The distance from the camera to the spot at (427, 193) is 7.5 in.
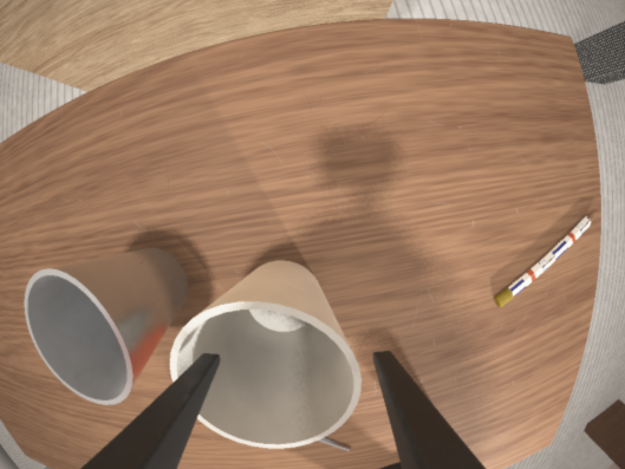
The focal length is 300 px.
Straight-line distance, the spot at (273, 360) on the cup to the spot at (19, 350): 13.5 in.
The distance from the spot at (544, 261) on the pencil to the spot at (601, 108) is 72.1 in.
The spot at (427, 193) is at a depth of 7.5 in.
